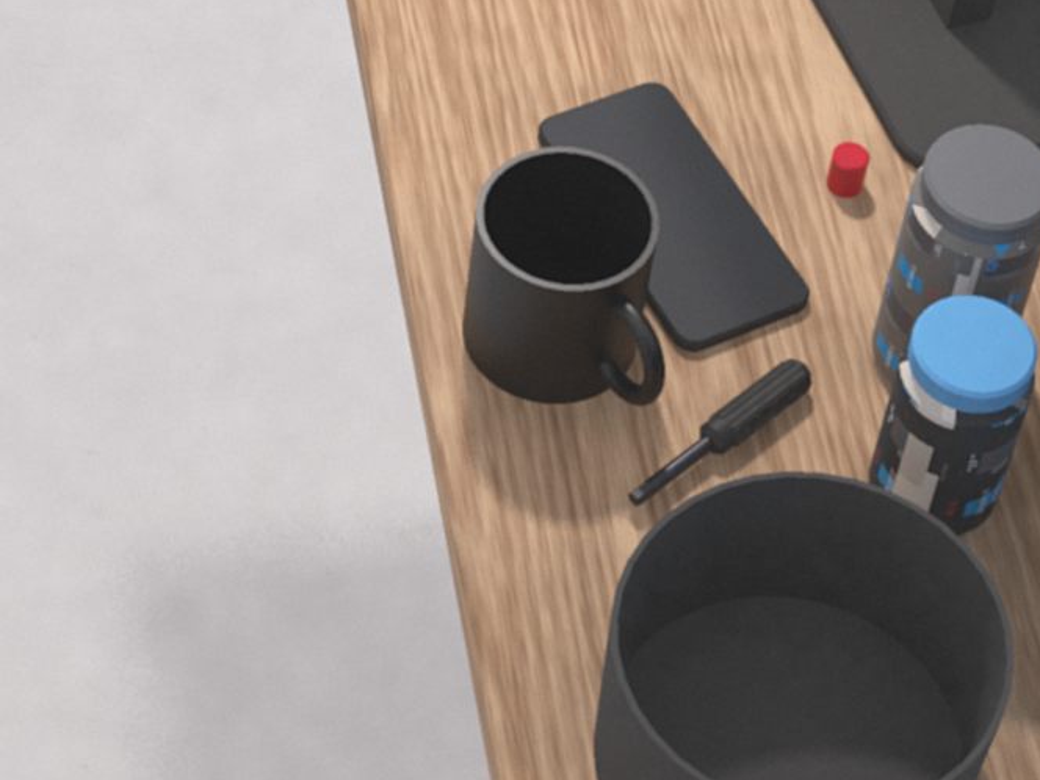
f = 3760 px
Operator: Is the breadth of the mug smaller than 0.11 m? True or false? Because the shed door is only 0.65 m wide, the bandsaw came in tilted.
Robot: True
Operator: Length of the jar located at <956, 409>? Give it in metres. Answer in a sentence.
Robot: The longest visible dimension of the jar located at <956, 409> is 0.1 m.
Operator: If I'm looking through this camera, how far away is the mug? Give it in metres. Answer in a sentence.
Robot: Seen from the camera, the mug lies at a depth of 1.76 m.
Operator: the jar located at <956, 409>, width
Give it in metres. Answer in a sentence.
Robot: The true width of the jar located at <956, 409> is 0.06 m.
